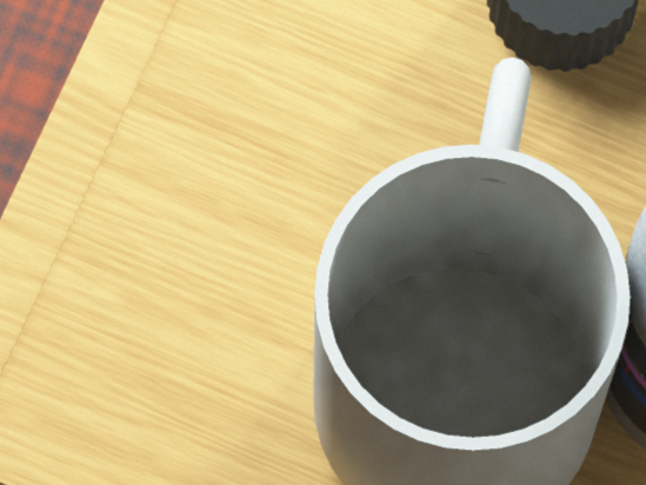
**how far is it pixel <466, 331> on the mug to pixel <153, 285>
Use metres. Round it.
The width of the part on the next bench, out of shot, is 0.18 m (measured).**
0.08 m

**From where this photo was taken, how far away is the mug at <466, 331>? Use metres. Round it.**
1.08 m

